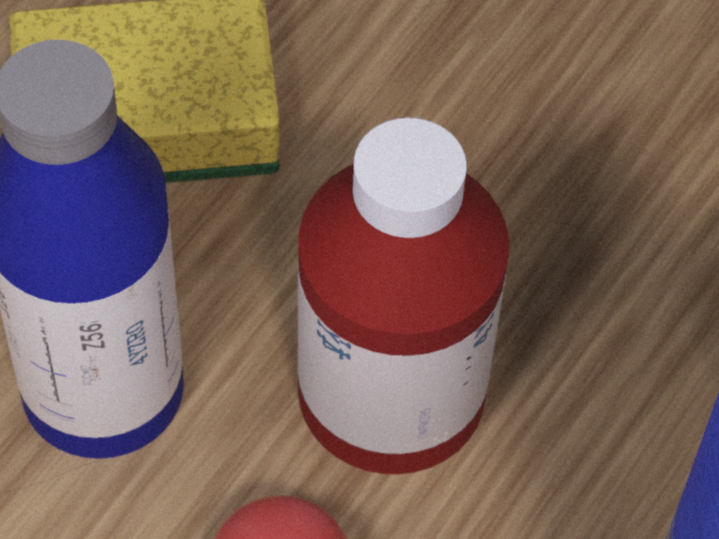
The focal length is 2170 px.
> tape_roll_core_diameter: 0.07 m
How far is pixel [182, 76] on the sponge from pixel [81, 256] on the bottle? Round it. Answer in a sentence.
It's about 0.15 m.
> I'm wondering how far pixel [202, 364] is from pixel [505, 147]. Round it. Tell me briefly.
Looks like 0.13 m.
